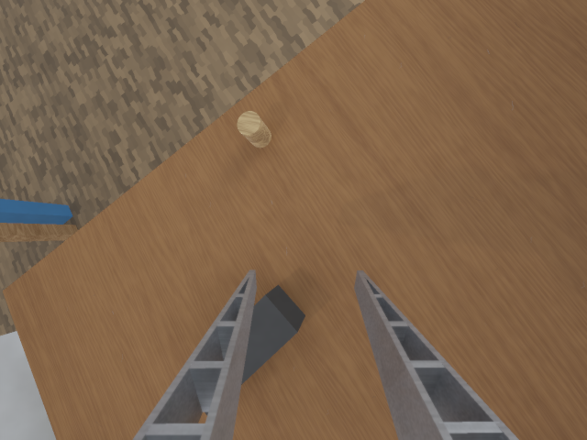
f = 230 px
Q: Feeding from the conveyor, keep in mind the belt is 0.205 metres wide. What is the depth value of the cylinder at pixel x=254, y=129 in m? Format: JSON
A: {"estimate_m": 0.193}
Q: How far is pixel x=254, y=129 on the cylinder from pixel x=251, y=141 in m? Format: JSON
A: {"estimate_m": 0.017}
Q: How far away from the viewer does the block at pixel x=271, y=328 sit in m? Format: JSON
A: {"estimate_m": 0.175}
